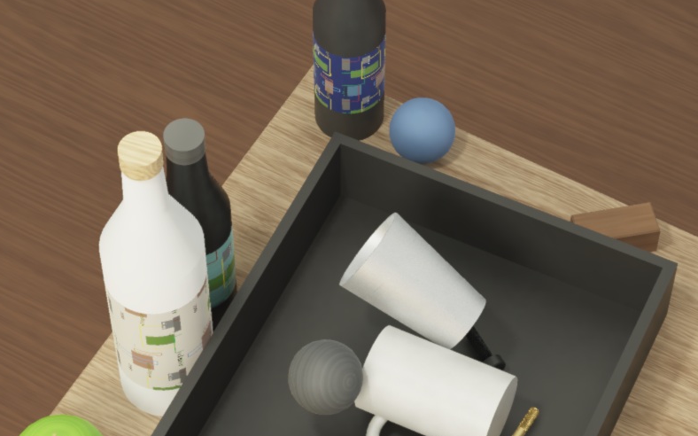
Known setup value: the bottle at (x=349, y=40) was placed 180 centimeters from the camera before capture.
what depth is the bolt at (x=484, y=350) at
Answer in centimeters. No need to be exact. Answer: 177
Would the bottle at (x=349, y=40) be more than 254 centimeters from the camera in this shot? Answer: no
